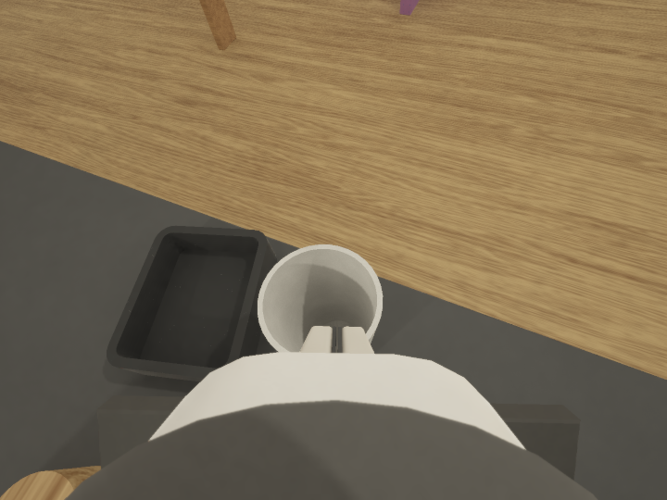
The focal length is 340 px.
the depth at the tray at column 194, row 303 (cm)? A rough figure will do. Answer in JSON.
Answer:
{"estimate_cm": 31}
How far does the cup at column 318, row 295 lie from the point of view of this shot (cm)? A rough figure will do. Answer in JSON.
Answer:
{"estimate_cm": 24}
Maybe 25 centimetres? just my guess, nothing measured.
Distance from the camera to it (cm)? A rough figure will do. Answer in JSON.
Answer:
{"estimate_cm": 24}
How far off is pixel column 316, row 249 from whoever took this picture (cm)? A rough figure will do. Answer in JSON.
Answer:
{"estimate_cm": 20}
